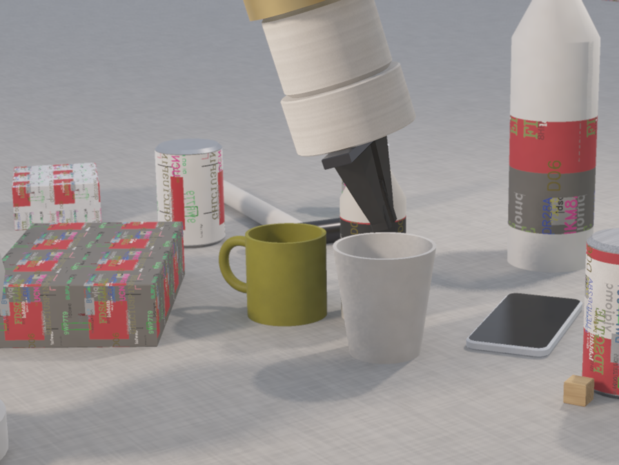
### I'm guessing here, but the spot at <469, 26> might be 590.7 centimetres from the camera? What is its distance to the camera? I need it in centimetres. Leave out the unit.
357.1

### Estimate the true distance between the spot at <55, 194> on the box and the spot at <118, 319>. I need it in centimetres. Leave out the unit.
44.2

